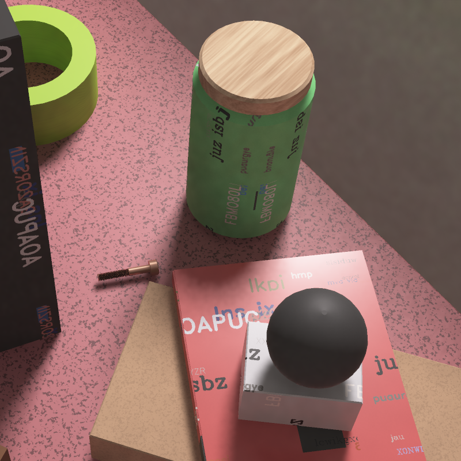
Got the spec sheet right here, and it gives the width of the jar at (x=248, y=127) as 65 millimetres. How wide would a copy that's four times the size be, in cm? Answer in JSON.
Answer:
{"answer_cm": 26}
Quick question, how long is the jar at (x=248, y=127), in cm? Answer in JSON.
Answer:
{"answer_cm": 13.4}
